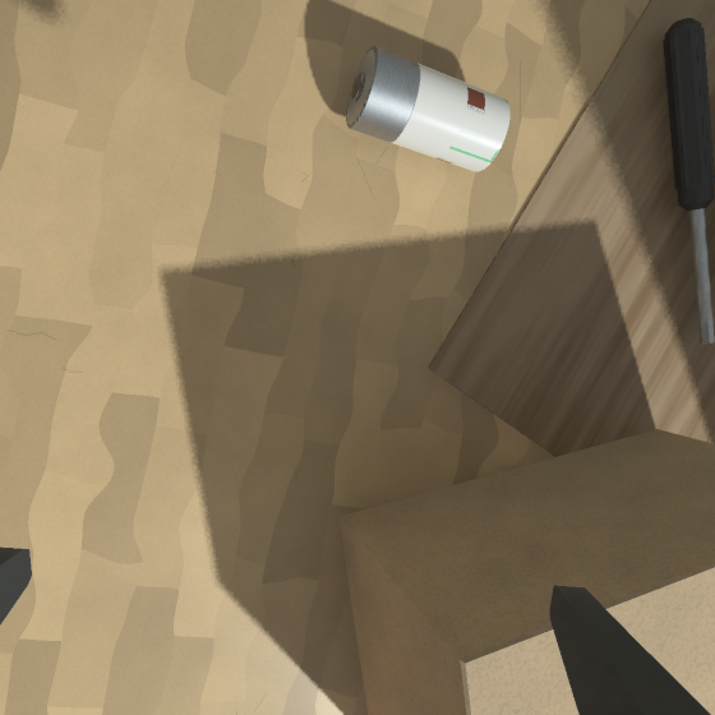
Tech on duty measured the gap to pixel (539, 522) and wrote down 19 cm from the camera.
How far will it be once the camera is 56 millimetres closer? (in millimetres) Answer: 134 millimetres
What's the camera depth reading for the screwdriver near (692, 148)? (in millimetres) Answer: approximately 240 millimetres
